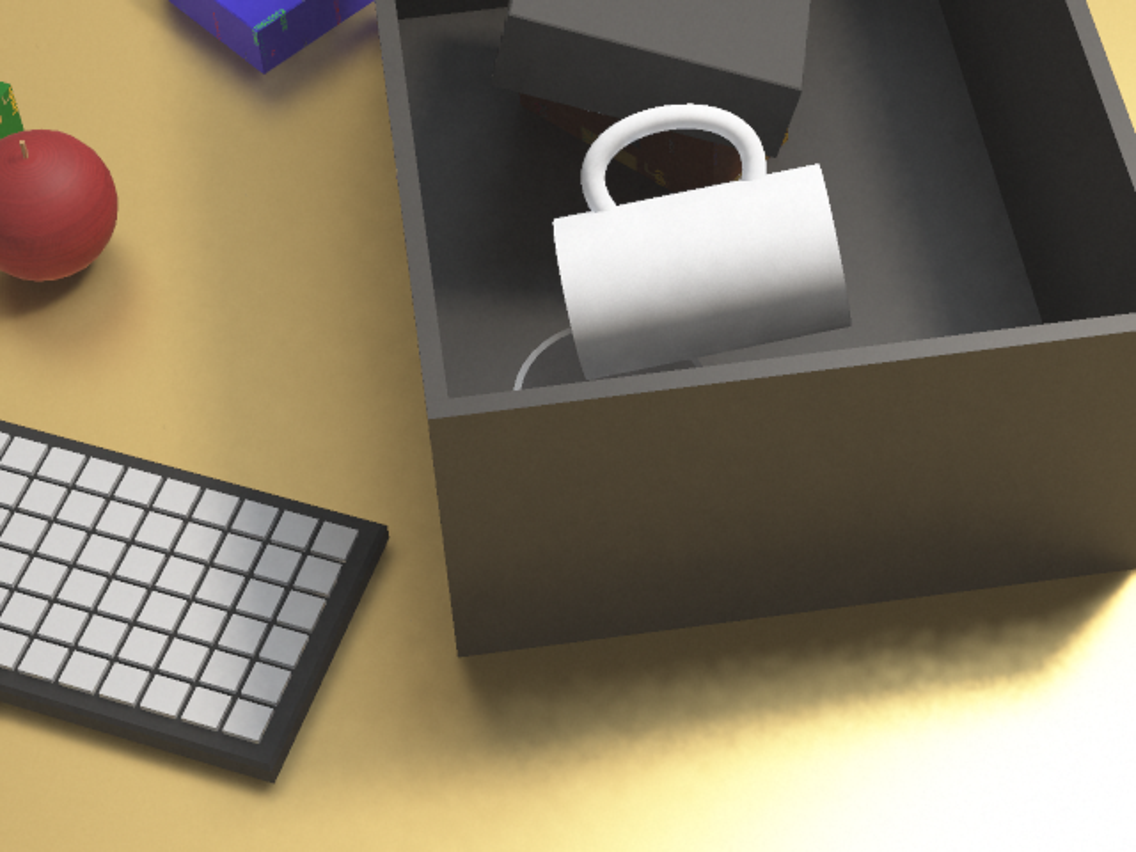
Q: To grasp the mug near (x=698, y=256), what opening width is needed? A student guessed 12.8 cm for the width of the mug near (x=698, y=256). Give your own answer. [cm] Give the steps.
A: Distance ≈ 102.0 cm
Edges: (558, 256), (828, 201)
Size in pixels = sqrt((828 - 558)^2 + (256 - 201)^2) = 276 px
Focal length ≈ 2510 px
Actual size = distance * size in pixels / focal length = 102.0 * 276 / 2510 = 11.2 cm
